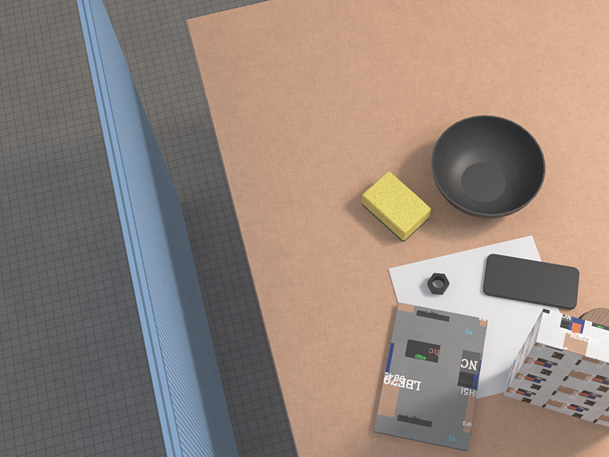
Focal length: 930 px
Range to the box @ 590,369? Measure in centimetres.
~125 centimeters
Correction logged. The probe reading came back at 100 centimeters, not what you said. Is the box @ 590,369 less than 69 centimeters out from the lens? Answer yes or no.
No
